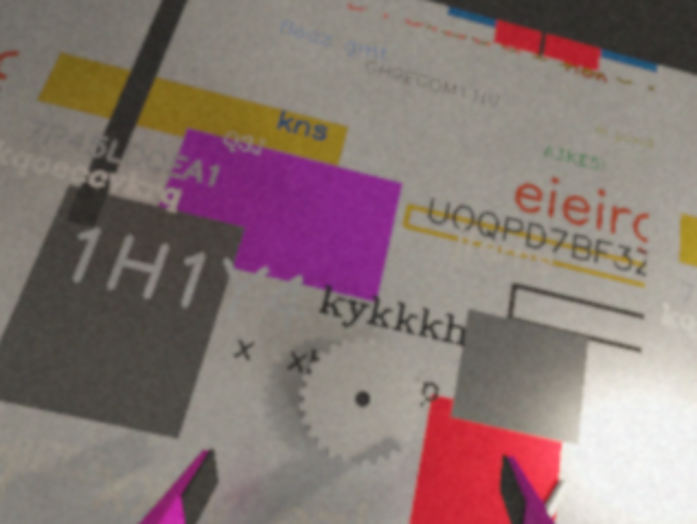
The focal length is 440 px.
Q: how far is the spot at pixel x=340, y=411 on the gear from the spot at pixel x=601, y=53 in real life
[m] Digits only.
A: 0.263
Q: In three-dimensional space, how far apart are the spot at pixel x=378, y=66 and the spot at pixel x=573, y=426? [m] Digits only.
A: 0.216
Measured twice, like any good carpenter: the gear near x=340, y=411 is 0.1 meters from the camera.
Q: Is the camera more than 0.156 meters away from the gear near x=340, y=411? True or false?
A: false
